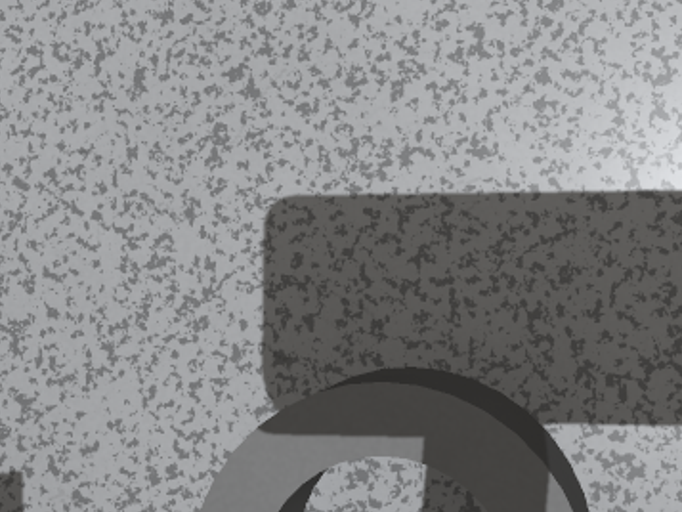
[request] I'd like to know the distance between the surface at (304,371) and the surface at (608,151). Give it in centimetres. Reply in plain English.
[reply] It's about 5.2 cm.
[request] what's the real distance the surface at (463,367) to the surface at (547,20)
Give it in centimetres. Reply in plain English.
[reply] Estimated: 4.9 cm.
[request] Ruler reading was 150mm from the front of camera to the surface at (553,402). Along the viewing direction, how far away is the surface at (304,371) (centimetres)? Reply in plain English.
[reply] The depth is 15.8 cm.
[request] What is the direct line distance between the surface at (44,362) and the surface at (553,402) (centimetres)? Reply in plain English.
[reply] 7.3 cm
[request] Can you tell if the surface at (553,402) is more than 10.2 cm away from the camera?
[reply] Yes
